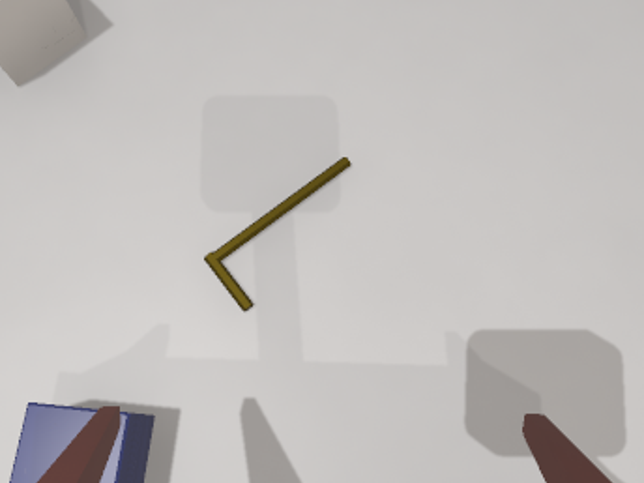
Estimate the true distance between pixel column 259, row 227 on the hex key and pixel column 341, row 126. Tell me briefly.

Pixel column 259, row 227 on the hex key and pixel column 341, row 126 are 0.064 meters apart.

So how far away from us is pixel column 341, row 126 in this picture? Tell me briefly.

The distance from the camera to pixel column 341, row 126 is 0.285 meters.

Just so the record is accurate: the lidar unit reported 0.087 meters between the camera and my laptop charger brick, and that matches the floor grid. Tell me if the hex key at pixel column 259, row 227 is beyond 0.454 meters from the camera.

No.

